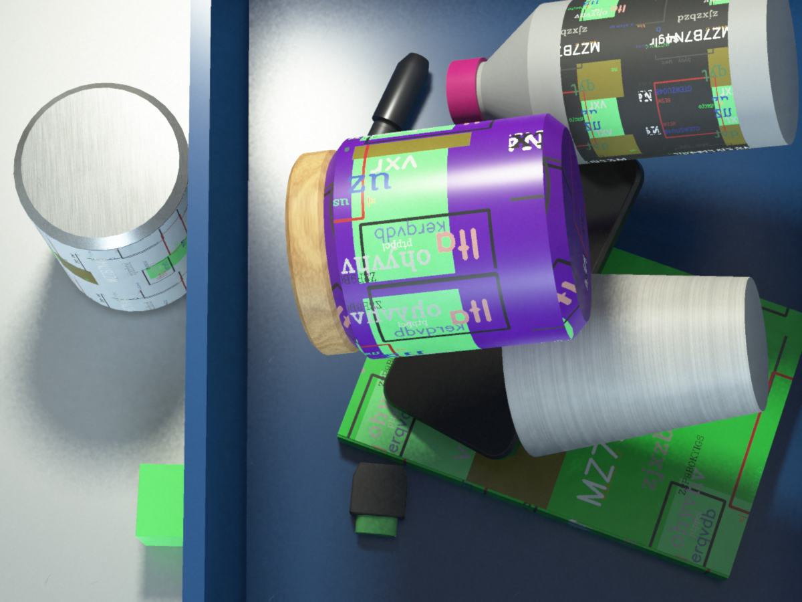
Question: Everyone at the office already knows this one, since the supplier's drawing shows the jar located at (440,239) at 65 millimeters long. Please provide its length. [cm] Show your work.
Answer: Physical size ≈ 6.5 cm (given)
Answer: 6.5 cm
